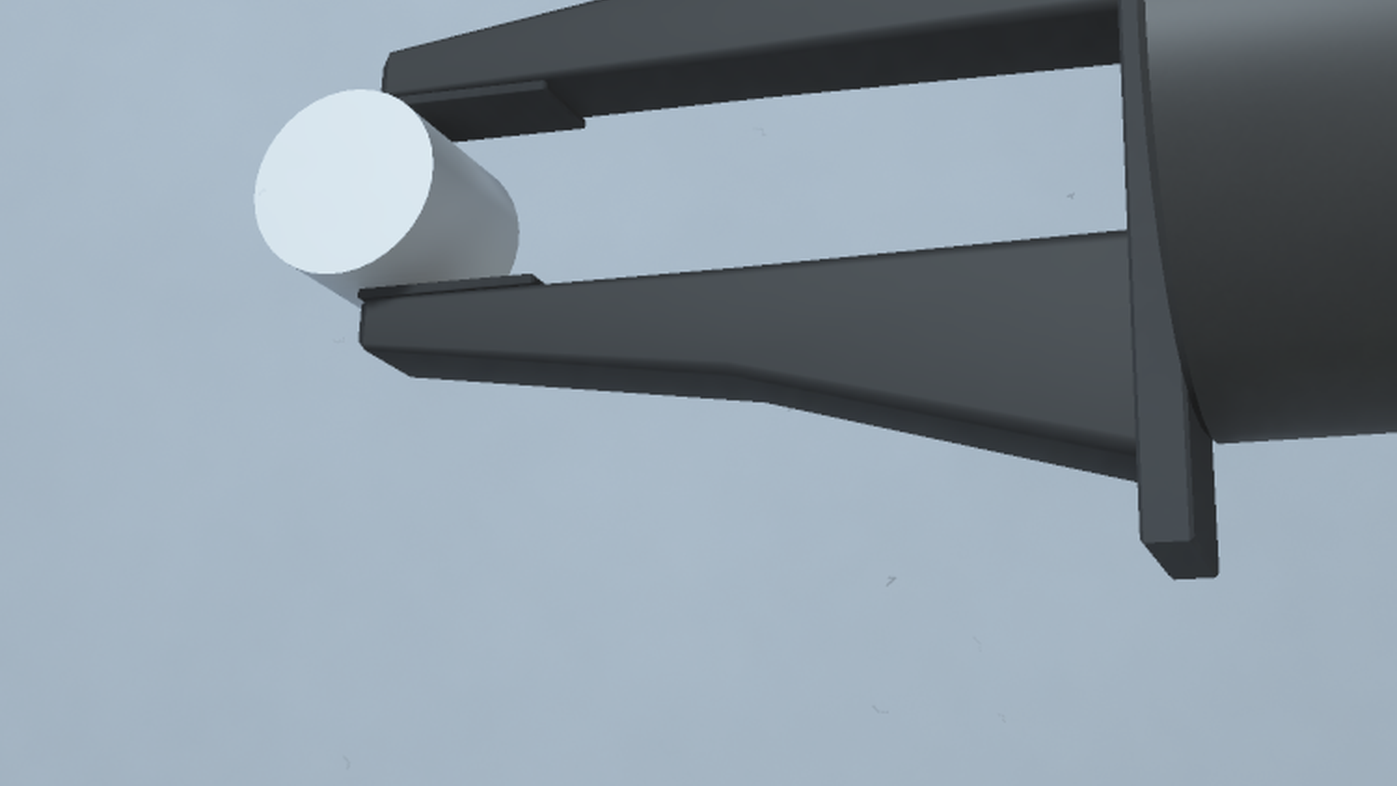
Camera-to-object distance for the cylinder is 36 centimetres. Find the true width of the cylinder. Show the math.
Distance from the camera ≈ 36.0 cm (from the question)
Edges: (281, 130), (462, 279)
Span in the image = √((462 − 281)² + (279 − 130)²) = 234 px
Focal length ≈ 2240 px
True span = distance from the camera × span in the image ÷ focal length = 36.0 × 234 ÷ 2240 = 3.8 cm
